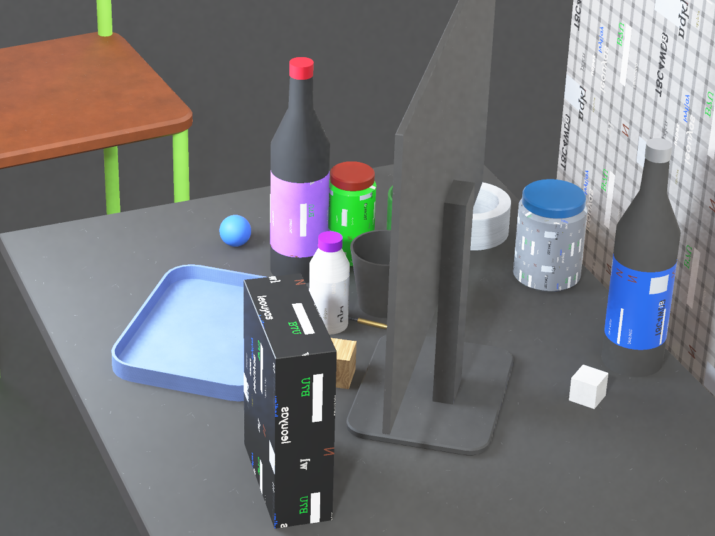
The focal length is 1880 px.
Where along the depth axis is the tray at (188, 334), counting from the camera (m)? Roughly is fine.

2.3 metres

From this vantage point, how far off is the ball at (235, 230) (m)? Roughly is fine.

2.5 metres

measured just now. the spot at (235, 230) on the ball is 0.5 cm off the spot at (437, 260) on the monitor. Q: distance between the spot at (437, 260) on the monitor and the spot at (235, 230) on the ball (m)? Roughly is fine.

It looks closer to 0.5 metres, so I'd double-check that 0.5 cm.

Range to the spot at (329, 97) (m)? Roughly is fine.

4.5 metres

